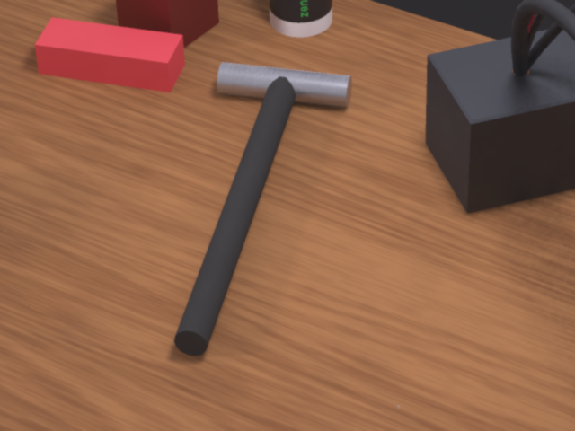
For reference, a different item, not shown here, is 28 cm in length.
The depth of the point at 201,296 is 143 cm.
